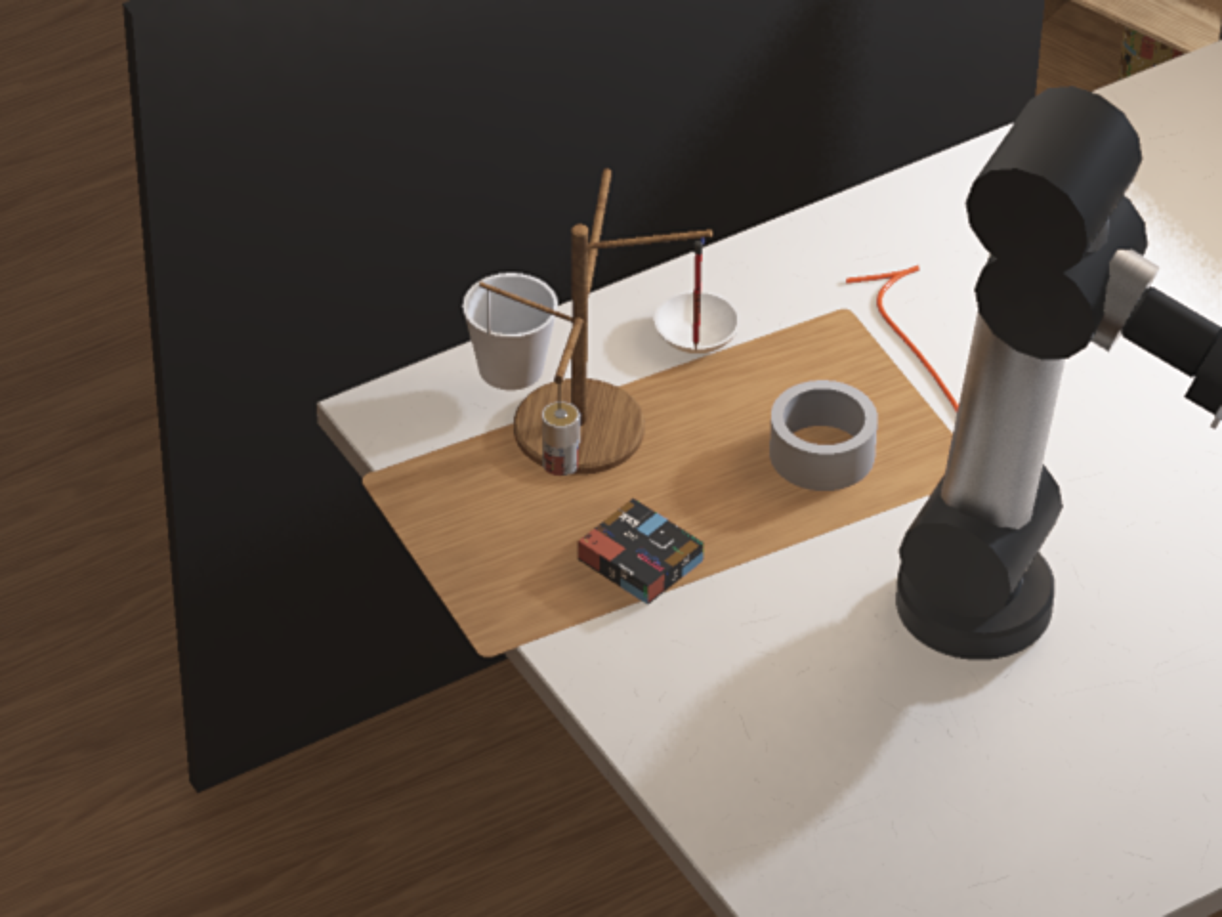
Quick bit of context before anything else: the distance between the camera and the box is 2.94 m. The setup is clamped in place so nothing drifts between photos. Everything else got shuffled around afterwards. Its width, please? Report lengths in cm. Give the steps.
Depth ≈ 294.0 cm (from the question)
Edge pixels: (599, 524), (681, 577)
Size in pixels = √((681 − 599)² + (577 − 524)²) = 98 px
Focal length ≈ 4480 px
Real size = depth × size in pixels / focal length = 294.0 × 98 / 4480 = 6.4 cm
